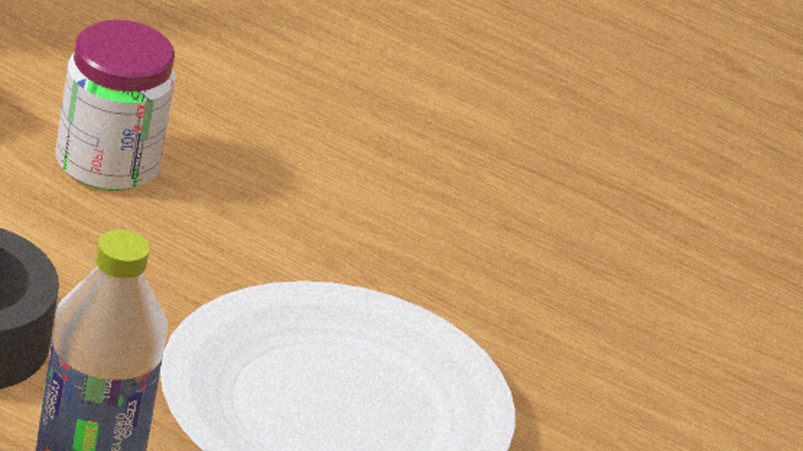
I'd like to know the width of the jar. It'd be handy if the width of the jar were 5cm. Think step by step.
Distance from the camera ≈ 272.4 cm
Edge pixels: (64, 96), (168, 113)
Span in pixels = √((168 − 64)² + (113 − 96)²) = 105 px
Focal length ≈ 4120 px
Actual span = distance from the camera × span in pixels / focal length = 272.4 × 105 / 4120 = 6.9 cm
